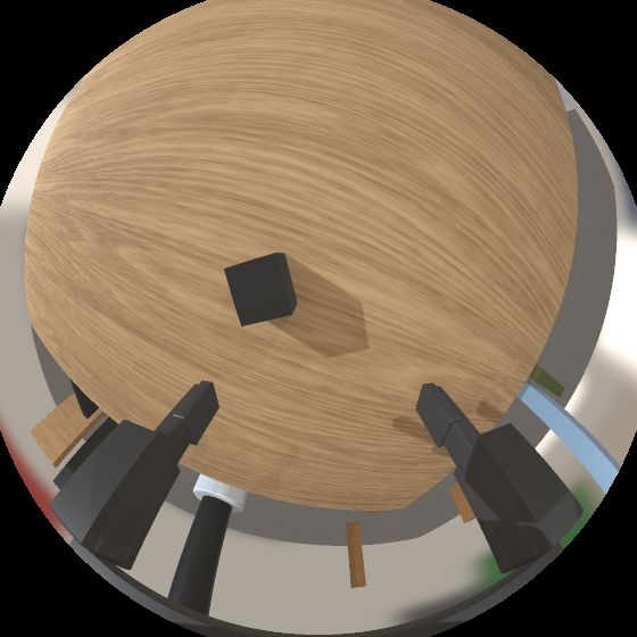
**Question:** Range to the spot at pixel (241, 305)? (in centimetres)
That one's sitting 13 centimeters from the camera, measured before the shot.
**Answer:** 13 centimetres

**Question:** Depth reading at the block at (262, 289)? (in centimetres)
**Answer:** 12.7 centimetres

